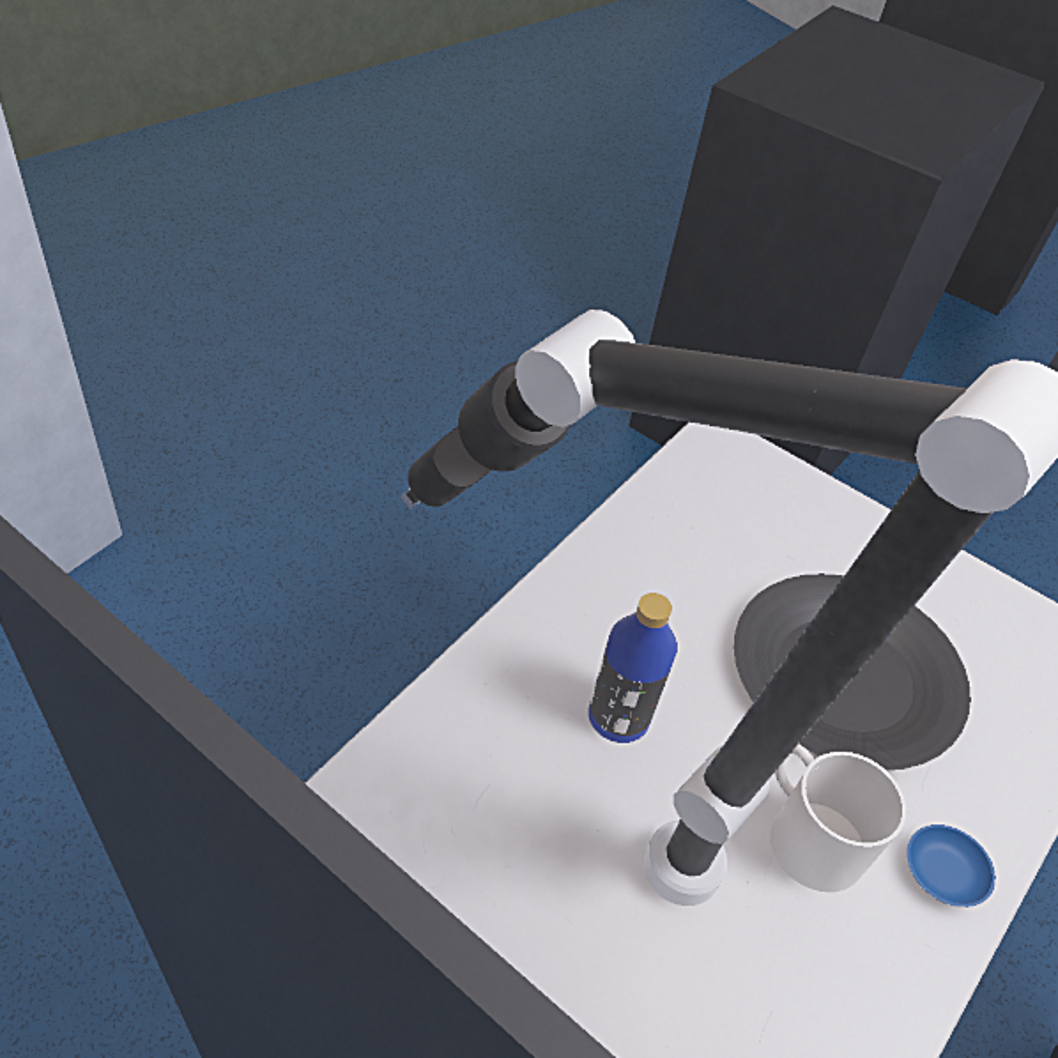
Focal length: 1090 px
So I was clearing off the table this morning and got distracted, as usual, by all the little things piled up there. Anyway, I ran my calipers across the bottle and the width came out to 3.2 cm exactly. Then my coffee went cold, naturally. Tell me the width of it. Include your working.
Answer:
Physical size: about 3.2 cm (your figure)
No estimate is needed, so the answer is 3.2 cm.
